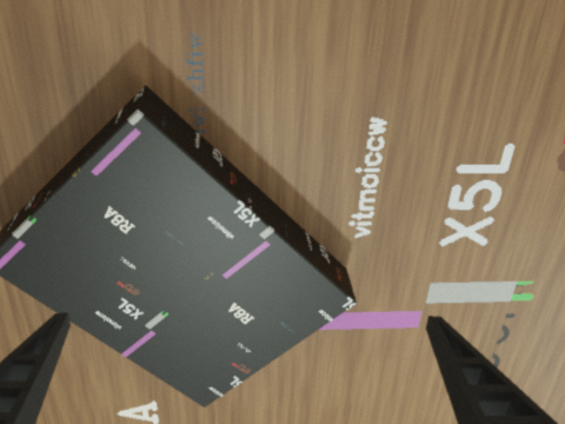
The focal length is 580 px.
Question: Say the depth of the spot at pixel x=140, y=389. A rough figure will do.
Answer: 0.37 m

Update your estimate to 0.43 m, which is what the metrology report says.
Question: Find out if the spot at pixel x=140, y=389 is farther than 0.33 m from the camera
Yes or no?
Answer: Yes

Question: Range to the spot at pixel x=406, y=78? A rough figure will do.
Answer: 0.32 m

